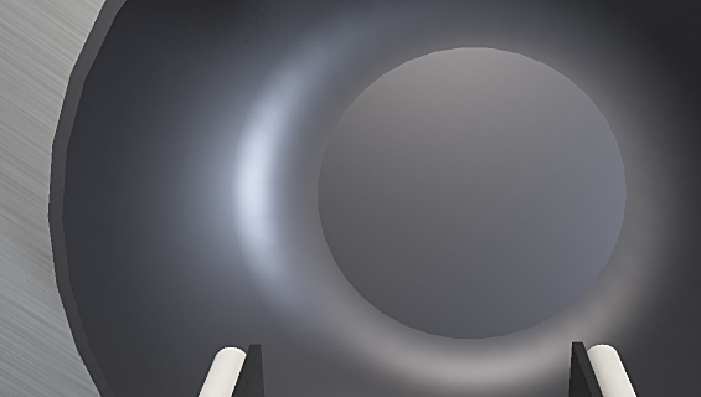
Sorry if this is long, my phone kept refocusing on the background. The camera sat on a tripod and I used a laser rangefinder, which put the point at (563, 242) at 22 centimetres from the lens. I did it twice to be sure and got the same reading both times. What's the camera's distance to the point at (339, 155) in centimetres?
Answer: 21.9 centimetres from the camera.
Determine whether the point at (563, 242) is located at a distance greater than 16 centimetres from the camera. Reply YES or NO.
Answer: YES
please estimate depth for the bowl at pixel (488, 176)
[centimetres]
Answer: The depth is 21.6 centimetres.
